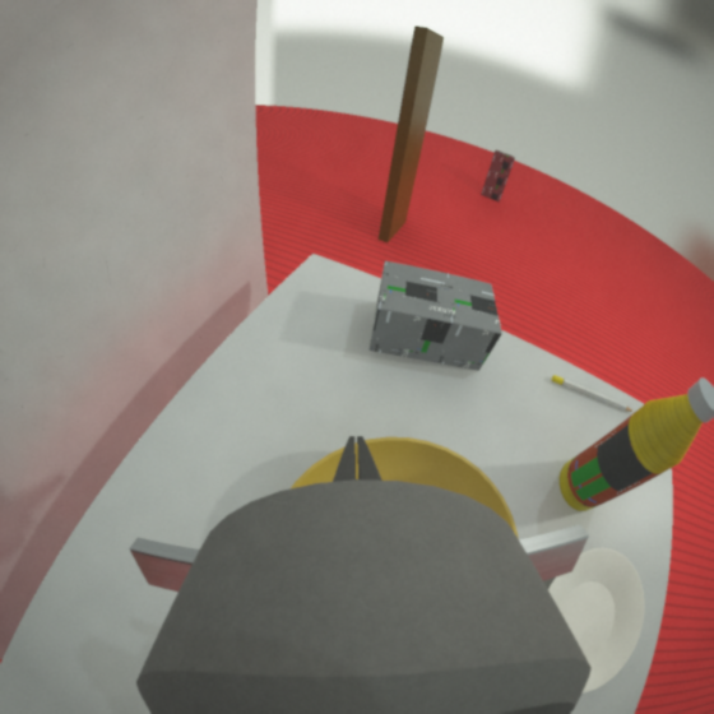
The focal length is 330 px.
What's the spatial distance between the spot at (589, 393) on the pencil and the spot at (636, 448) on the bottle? ~174 mm
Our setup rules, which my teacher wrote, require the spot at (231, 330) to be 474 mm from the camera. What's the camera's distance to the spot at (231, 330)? ~519 mm
